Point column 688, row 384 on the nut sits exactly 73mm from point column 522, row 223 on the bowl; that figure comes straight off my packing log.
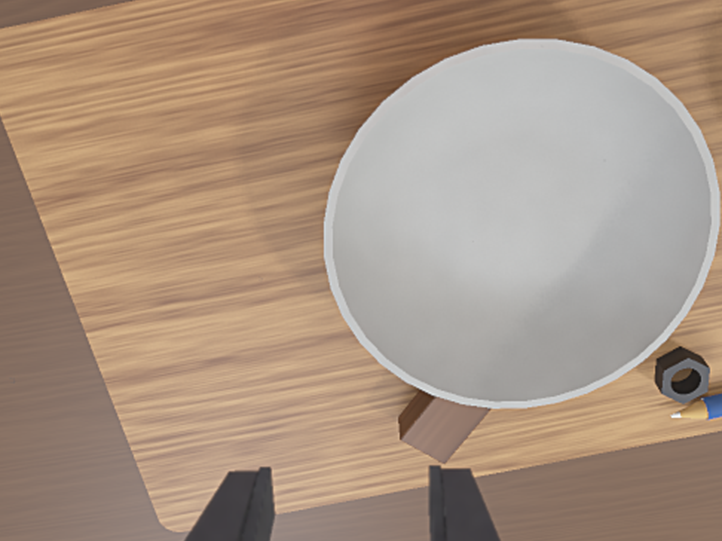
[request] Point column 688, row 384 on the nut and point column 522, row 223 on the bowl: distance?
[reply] 73mm
